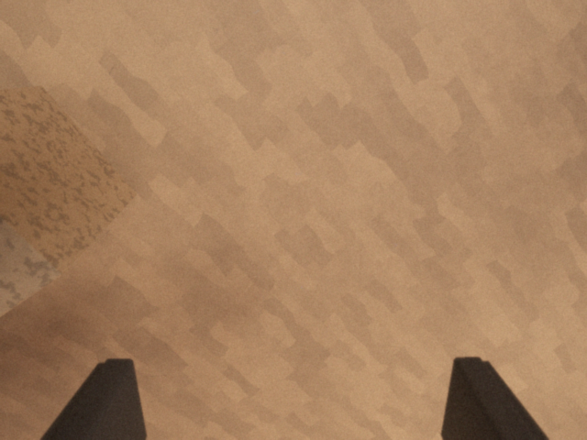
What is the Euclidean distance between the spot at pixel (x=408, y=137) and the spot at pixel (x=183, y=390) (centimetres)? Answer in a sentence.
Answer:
I get 19.6 centimetres.
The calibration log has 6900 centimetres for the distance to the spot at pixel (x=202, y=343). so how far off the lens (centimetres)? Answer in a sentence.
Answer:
Roughly 22.7 centimetres. The 6900 centimetres figure must have the wrong number or unit.
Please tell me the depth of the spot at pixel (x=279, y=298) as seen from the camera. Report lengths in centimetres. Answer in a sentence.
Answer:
I'd estimate 22 centimetres.
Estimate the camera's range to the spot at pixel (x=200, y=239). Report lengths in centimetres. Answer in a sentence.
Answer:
Its depth is about 20.2 centimetres.
